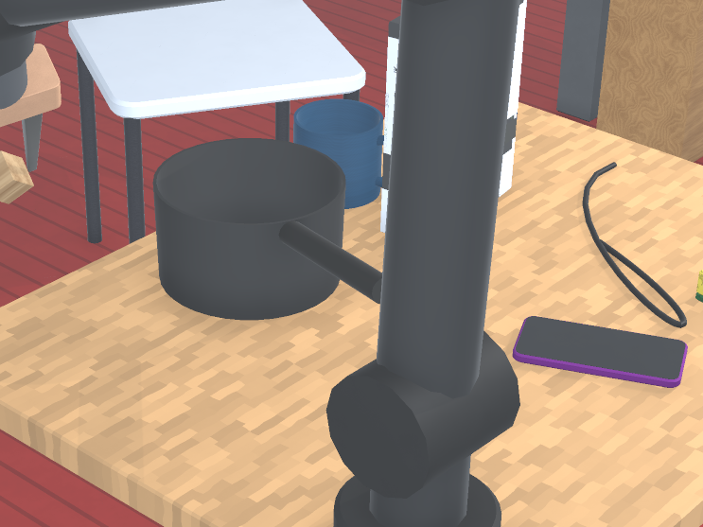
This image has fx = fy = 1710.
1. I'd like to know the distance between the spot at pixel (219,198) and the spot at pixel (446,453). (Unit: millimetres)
549
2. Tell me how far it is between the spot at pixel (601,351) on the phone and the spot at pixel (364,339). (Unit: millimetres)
200
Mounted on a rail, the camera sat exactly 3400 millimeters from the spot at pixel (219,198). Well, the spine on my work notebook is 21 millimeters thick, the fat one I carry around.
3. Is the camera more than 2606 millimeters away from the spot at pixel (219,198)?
Yes
